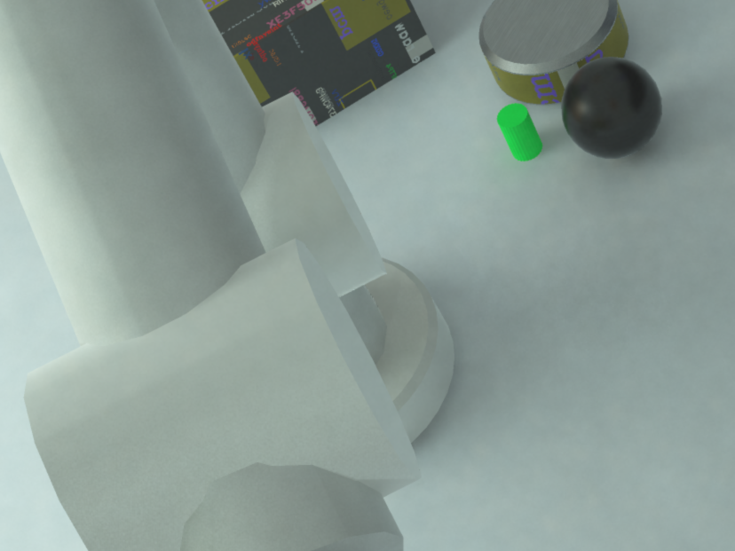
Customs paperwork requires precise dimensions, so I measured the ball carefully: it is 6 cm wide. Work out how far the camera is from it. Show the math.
Real size ~ 6.0 cm (your figure)
Edge pixels: (561, 107), (661, 107)
Size in pixels = 661 - 561 = 100 px
Focal length ~ 1890 px
Depth = focal length * real size / size in pixels = 1890 * 6.0 / 100 = 113.4 cm
